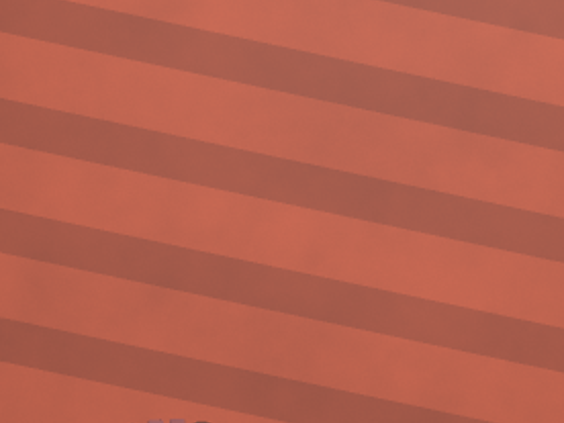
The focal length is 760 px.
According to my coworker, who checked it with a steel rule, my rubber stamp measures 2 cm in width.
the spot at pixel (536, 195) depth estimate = 33 cm
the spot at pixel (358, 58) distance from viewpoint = 32 cm
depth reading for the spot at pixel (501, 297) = 33 cm
